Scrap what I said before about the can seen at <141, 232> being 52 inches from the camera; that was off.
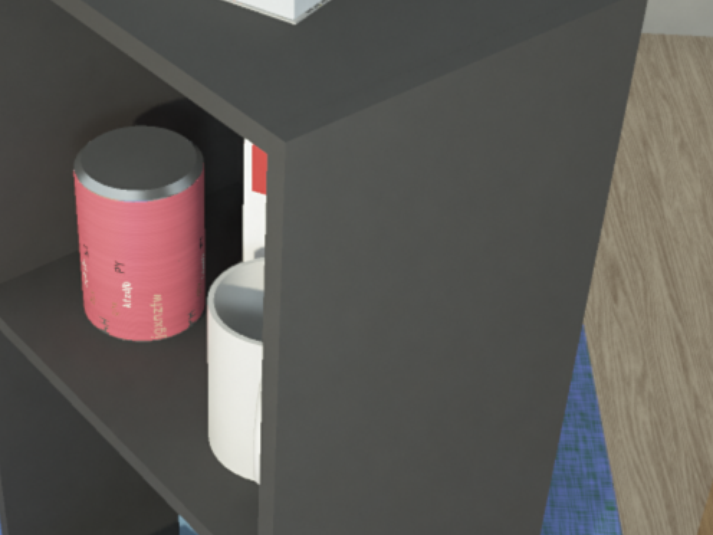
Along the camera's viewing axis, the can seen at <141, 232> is 32.3 inches out.
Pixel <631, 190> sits 113.8 inches from the camera.
